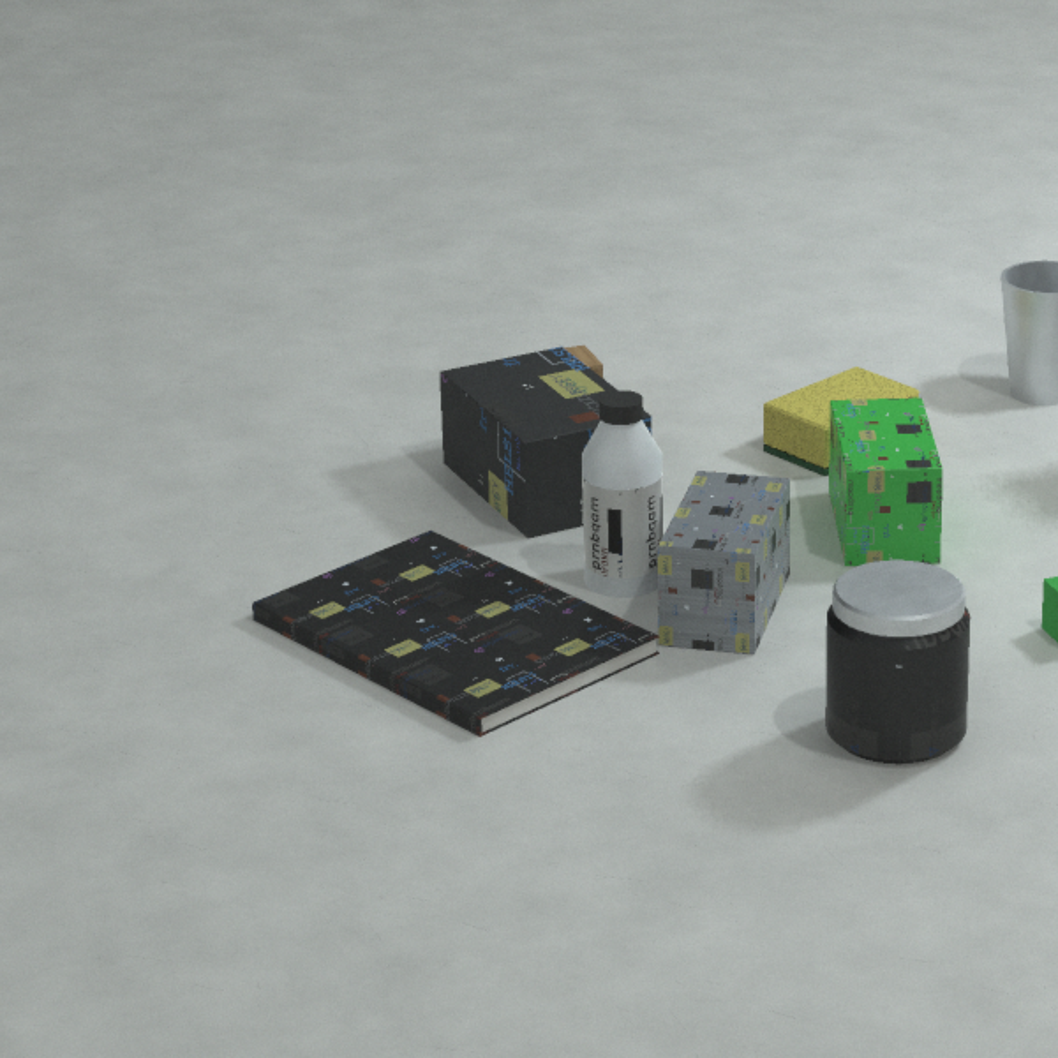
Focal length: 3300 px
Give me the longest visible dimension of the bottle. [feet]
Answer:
around 0.5 ft
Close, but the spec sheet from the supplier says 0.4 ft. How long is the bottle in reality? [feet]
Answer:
0.4 ft
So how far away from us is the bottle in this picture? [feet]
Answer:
around 6.2 ft
